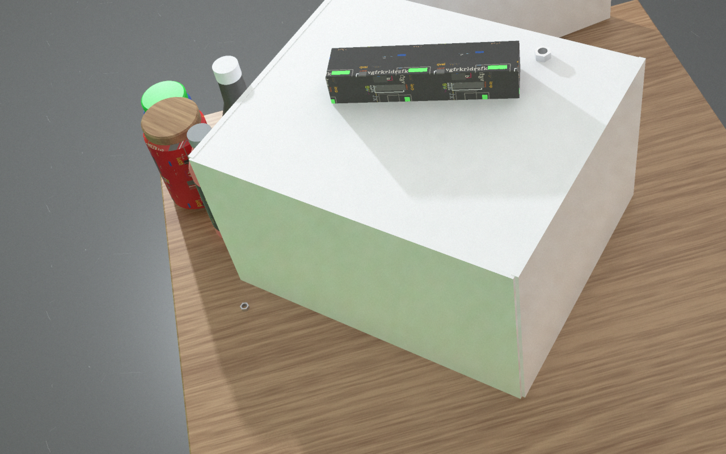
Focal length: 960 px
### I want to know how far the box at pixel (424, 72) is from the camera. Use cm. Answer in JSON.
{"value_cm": 99.2}

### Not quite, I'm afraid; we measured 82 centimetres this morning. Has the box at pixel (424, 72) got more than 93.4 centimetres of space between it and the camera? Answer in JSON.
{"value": false}

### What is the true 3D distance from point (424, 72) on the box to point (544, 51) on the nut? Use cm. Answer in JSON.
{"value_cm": 11.8}

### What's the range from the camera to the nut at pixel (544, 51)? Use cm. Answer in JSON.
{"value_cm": 85.7}

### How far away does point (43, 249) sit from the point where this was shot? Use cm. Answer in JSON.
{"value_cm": 181.8}

